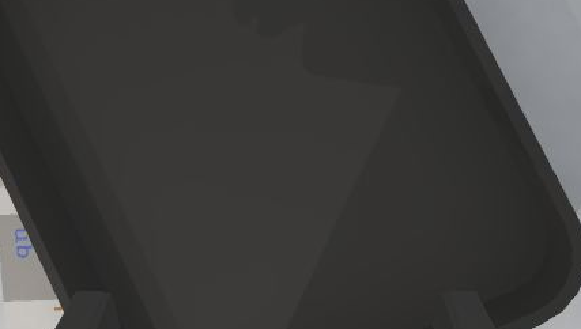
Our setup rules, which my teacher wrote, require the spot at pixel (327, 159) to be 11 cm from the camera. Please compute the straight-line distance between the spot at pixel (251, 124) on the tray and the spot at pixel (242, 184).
2.5 cm
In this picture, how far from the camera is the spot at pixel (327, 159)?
Approximately 20 cm.
